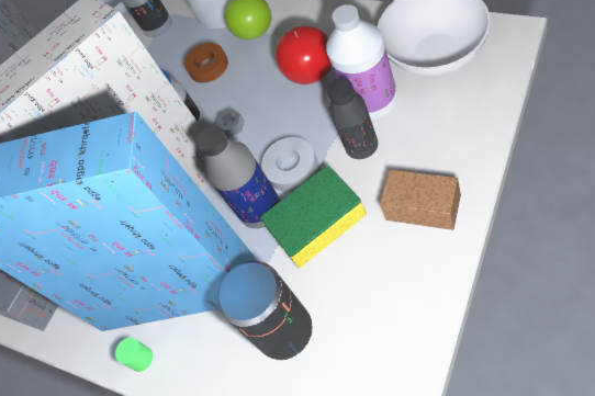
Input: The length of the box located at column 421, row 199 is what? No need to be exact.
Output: 9 centimeters
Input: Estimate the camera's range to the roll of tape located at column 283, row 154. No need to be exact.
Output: 86 centimeters
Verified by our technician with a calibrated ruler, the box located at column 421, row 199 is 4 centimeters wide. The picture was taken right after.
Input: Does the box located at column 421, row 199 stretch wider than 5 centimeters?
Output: nope
